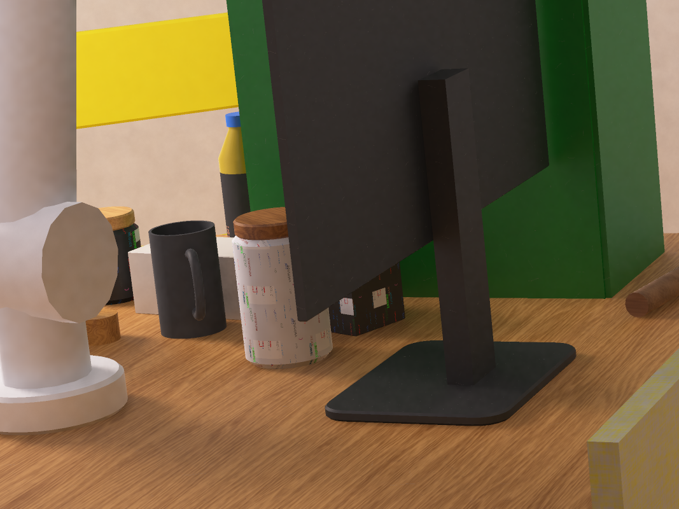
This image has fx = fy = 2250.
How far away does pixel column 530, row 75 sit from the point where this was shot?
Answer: approx. 2.16 m
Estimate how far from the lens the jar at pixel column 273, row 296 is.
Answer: approx. 2.09 m
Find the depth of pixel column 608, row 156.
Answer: approx. 2.23 m
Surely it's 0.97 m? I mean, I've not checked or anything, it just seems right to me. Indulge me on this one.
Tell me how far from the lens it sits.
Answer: approx. 2.23 m
